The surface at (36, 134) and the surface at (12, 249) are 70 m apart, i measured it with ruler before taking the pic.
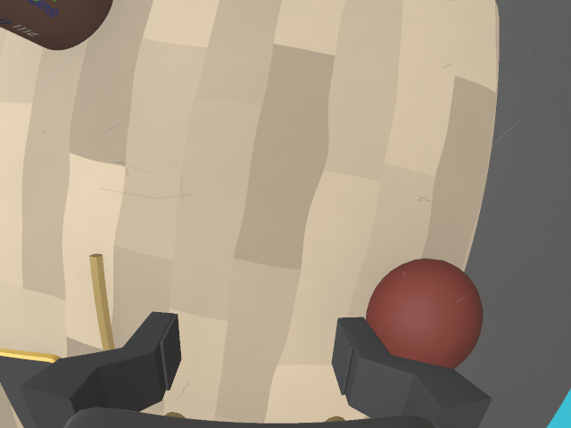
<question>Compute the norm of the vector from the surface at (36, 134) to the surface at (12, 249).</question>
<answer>Roughly 70mm. The 70 m figure must have the wrong number or unit.</answer>
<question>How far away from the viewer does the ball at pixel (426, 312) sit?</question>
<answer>Around 119mm.</answer>
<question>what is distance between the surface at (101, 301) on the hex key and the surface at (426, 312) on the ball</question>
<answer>153mm or so.</answer>
